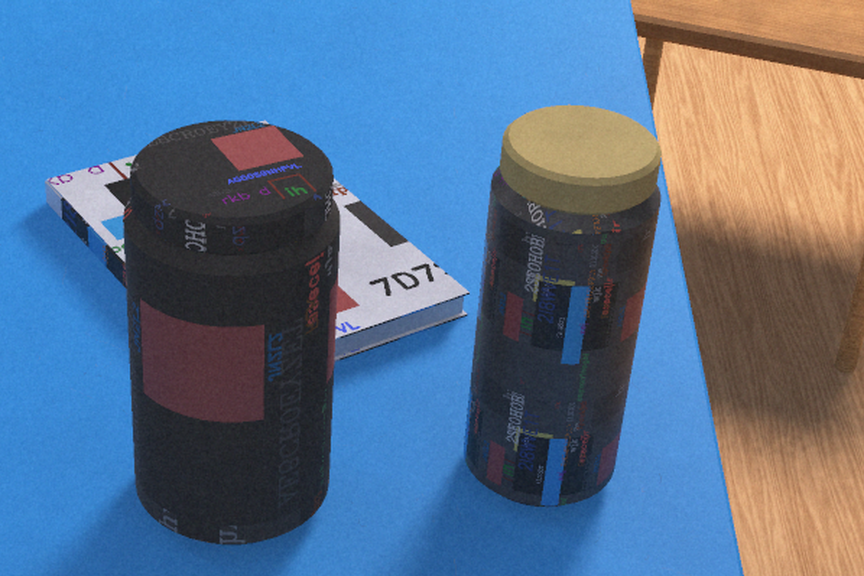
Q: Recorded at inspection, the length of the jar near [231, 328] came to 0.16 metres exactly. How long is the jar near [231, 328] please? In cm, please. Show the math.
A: Physical span ≈ 16.0 cm, as given
Answer: 16.0 cm
